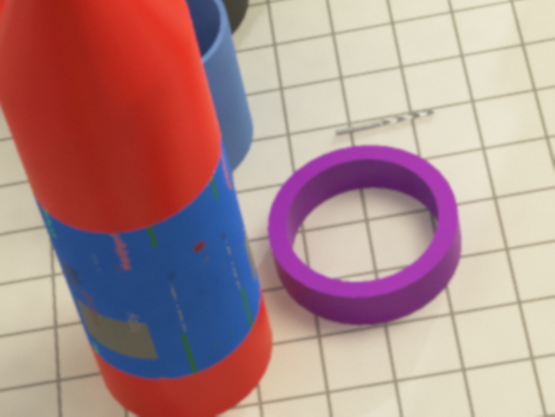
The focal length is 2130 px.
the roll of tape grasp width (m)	0.093
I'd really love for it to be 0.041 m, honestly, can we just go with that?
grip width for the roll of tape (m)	0.093
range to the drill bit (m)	1.129
